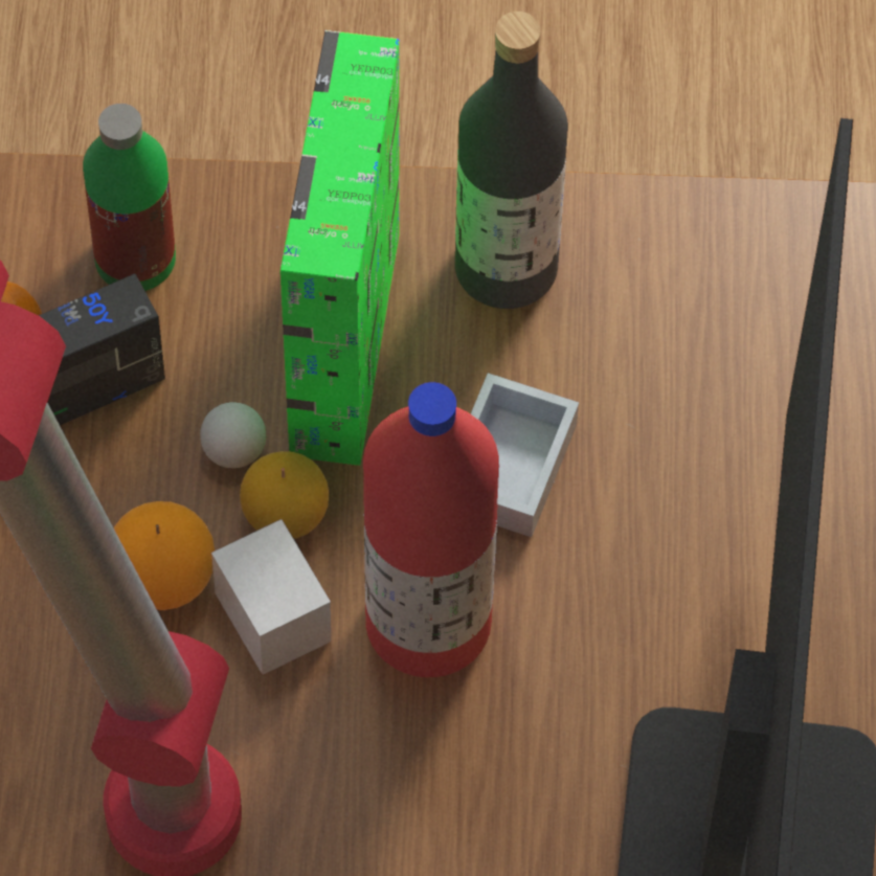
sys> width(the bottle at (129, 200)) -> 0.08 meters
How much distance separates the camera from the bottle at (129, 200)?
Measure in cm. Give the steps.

True size = 8.0 cm (your figure)
Endpoints: (87, 202), (169, 192)
Apparent size = √((169 − 87)² + (202 − 192)²) = 83 px
Focal length ≈ 3890 px
Distance = focal length × true size ÷ apparent size = 3890 × 8.0 ÷ 83 = 374.9 cm
